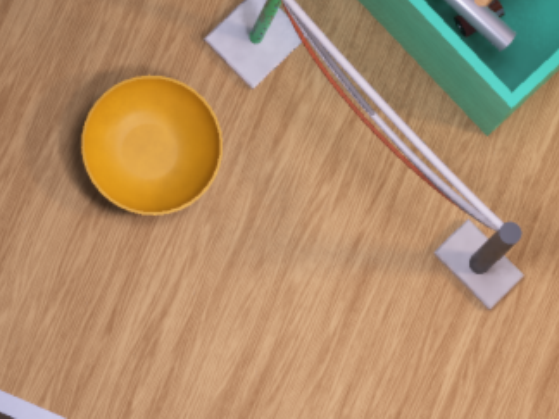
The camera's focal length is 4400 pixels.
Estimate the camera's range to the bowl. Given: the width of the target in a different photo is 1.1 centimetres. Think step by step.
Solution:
Actual size: about 15.1 cm
Opposite edges: (81, 145), (221, 145)
Size in the image = 221 - 81 = 140 px
Depth = focal length * actual size / size in the image = 4400 * 15.1 / 140 = 474.6 cm
